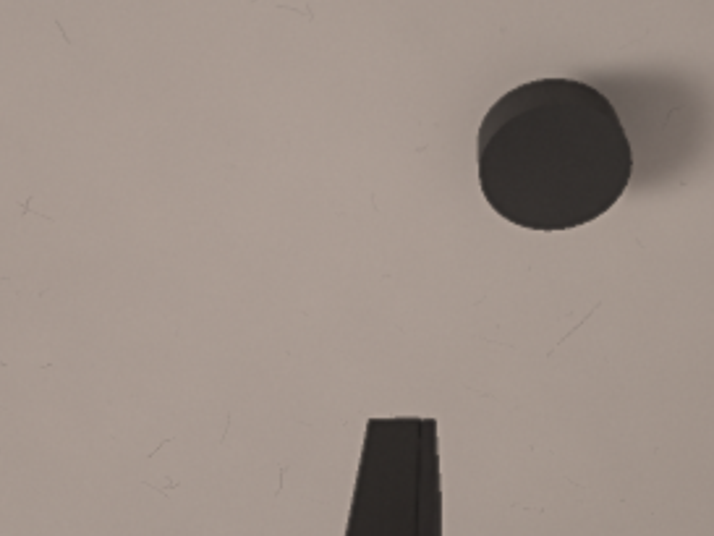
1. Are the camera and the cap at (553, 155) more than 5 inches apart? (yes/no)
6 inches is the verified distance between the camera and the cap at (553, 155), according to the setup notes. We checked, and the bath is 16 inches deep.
yes
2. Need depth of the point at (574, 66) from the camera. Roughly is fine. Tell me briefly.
The depth is 6 inches.
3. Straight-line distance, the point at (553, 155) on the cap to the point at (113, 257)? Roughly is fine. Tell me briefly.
I get 5 inches.
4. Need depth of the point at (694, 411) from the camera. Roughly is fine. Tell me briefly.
9 inches.
